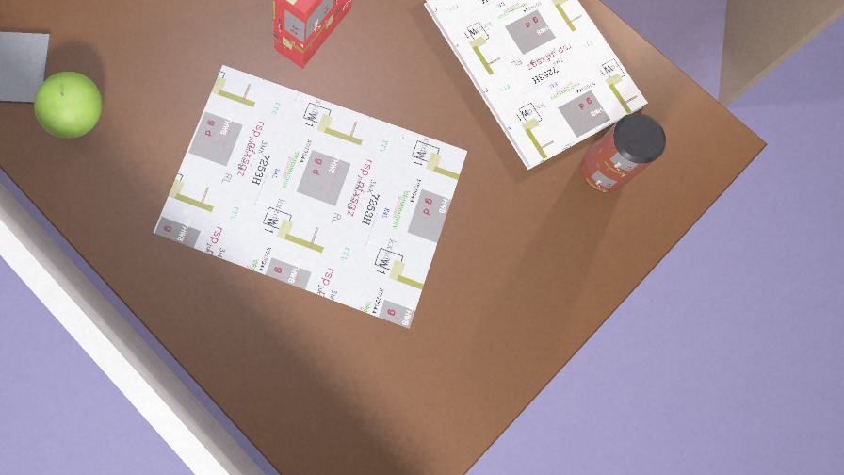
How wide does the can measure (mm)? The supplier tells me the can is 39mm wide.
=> 39mm
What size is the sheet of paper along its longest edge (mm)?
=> about 235mm
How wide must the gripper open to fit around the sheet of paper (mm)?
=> about 166mm
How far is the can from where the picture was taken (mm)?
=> about 870mm
